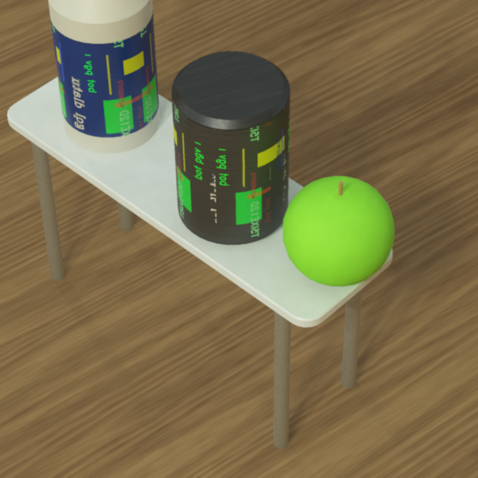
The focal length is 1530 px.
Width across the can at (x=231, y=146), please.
72 mm
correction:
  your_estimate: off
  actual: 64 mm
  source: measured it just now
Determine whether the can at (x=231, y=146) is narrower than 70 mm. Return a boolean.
true
